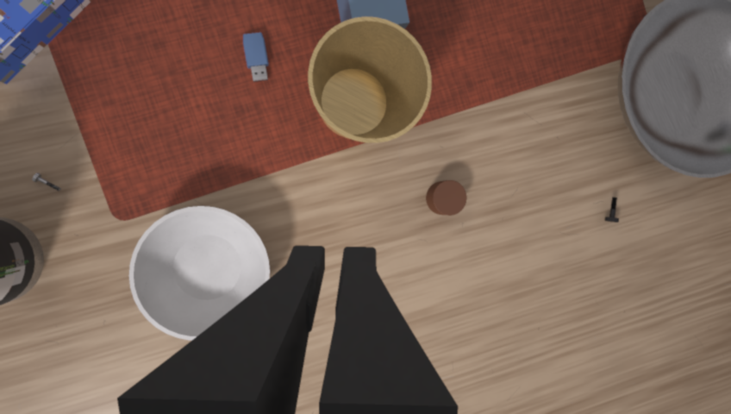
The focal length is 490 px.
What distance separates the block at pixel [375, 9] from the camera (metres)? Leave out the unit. 0.382
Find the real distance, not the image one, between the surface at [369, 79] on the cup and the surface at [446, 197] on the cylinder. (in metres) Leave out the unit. 0.121
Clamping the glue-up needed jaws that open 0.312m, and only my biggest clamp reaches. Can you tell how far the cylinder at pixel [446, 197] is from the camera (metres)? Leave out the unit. 0.419
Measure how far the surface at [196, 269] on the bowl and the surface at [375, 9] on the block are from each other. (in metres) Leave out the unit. 0.25
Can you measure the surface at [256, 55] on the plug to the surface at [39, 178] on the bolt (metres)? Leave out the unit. 0.191
